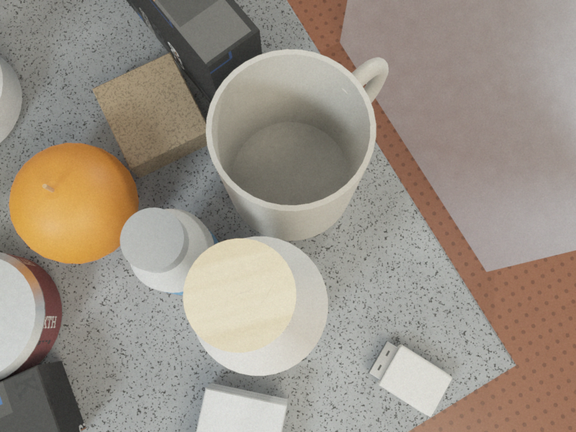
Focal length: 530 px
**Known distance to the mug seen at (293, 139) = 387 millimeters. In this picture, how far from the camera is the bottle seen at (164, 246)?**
Around 250 millimeters.

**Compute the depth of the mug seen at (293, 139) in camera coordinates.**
387 millimeters.

